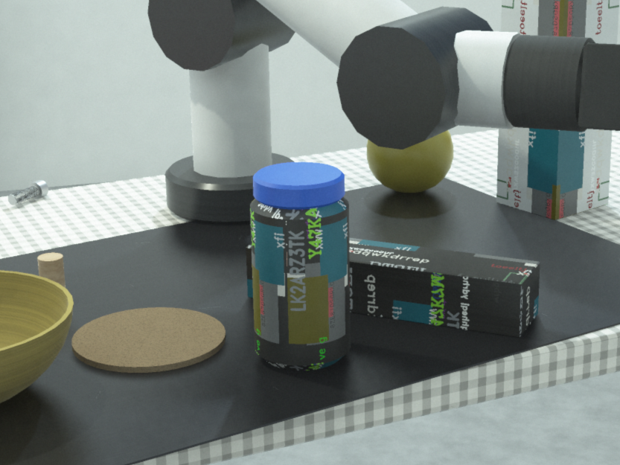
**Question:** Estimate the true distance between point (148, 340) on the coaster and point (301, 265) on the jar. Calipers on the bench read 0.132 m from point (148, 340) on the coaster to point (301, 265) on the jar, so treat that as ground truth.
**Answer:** Using the given value, 0.132 m.

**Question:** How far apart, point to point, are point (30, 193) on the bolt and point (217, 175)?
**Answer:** It comes to 0.181 m.

